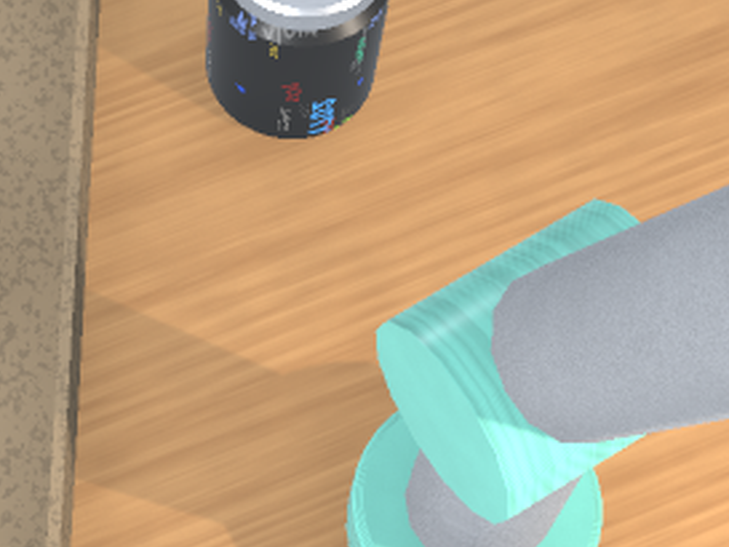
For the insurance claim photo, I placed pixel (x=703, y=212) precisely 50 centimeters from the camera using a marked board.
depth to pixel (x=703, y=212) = 50 centimeters
